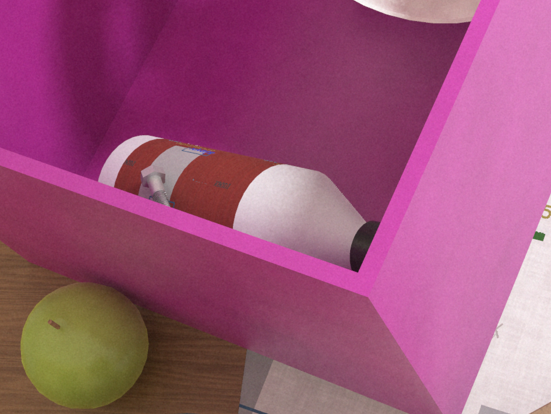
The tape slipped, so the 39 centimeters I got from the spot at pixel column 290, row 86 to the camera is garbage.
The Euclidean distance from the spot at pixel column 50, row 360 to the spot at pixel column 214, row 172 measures 14 centimeters.
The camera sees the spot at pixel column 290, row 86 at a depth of 71 centimeters.
